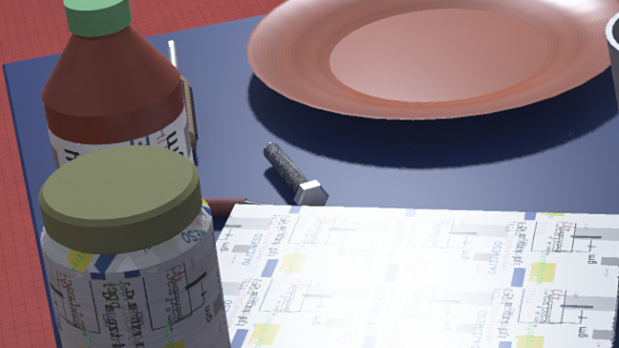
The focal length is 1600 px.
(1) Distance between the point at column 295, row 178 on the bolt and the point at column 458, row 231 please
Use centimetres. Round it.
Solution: Looks like 11 centimetres.
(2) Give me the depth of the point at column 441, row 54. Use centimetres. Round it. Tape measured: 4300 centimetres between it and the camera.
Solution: Roughly 99 centimetres. The 4300 centimetres figure must have the wrong number or unit.
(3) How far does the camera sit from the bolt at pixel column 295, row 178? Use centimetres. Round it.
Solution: Close to 86 centimetres.
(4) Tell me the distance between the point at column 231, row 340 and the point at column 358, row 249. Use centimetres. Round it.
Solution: Close to 9 centimetres.
